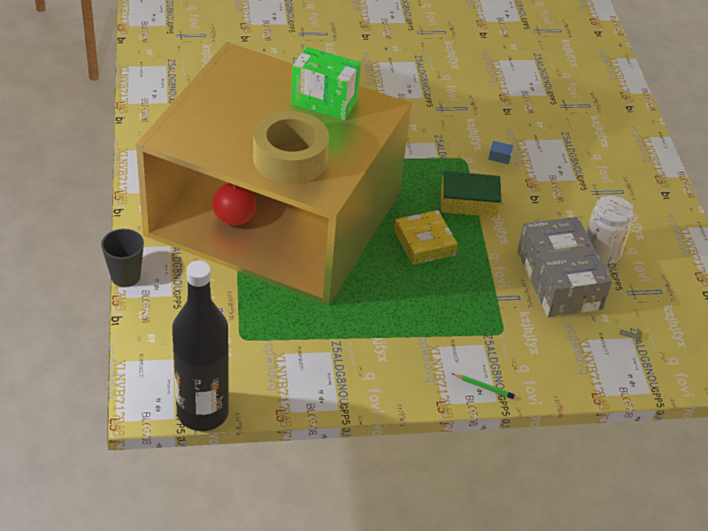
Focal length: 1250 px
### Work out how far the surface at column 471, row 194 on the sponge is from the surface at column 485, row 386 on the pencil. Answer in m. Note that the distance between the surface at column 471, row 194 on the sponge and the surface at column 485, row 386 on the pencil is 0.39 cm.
It looks closer to 0.39 m, so I'd double-check that 0.39 cm.

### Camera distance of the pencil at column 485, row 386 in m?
approx. 1.88 m

